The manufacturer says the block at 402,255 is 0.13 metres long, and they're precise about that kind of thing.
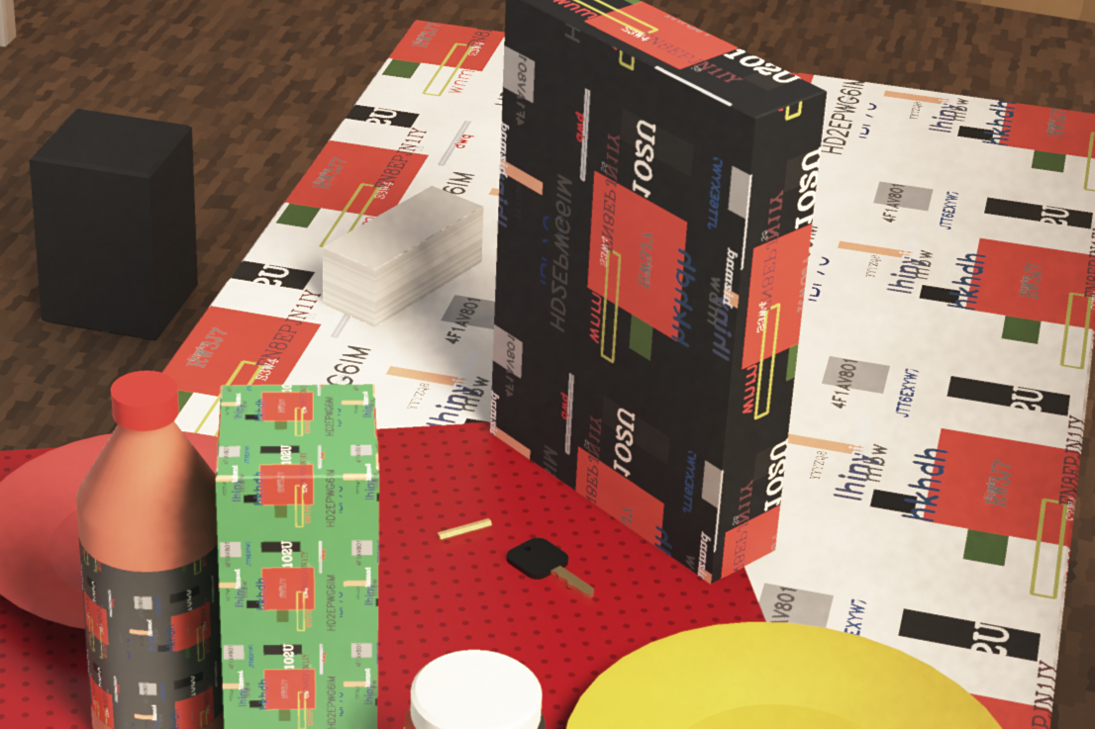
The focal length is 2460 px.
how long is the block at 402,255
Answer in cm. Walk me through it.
True size = 13.0 cm (your figure)
No estimate is needed, so the answer is 13.0 cm.
